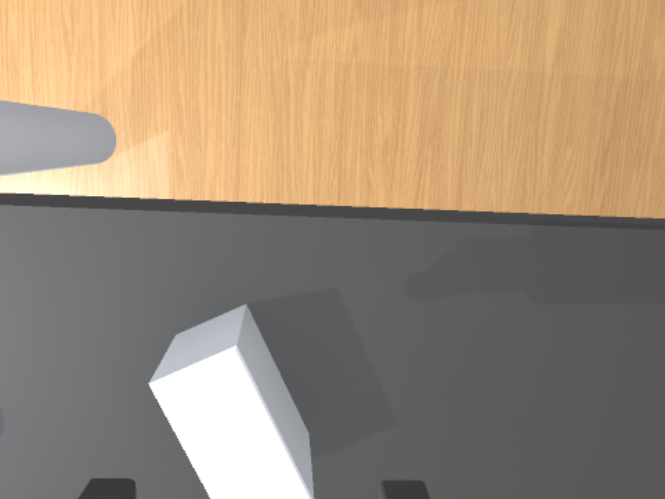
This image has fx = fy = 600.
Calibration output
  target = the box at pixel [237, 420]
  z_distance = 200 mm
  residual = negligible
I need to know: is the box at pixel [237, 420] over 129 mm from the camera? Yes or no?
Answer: Yes
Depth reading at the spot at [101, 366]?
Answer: Approximately 247 mm
